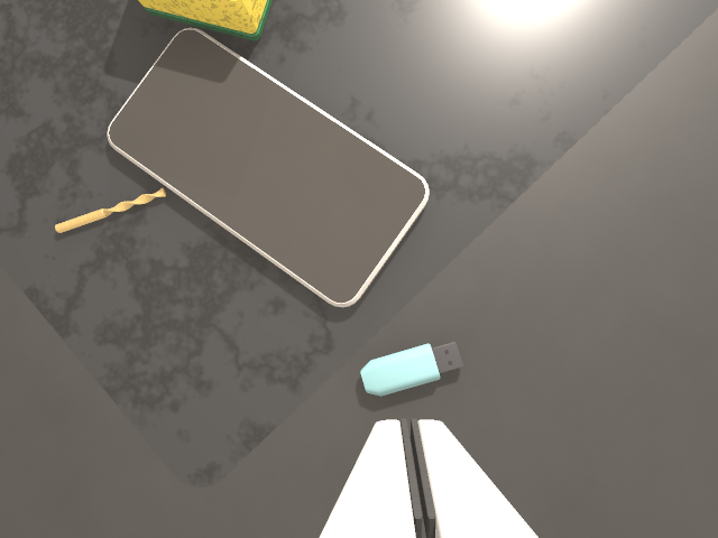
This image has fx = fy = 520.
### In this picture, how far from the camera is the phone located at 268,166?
26.1 cm

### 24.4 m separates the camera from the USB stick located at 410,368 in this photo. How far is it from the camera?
It looks closer to 24.4 cm, so I'd double-check that 24.4 m.

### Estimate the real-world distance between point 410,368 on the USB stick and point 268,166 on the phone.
12.1 cm

